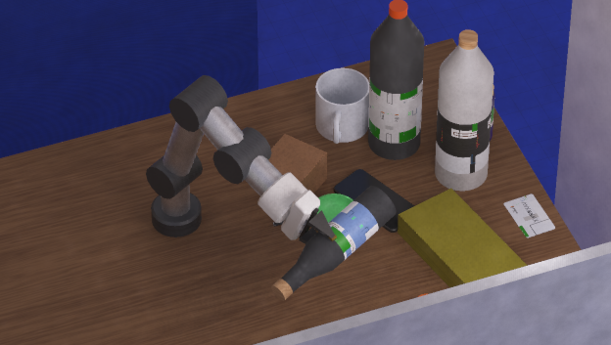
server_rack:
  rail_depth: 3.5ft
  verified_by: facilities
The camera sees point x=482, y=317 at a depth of 13.5ft.
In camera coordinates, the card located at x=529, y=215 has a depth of 15.8ft.
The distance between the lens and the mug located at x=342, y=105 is 15.9ft.
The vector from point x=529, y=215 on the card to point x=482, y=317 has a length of 2.4ft.
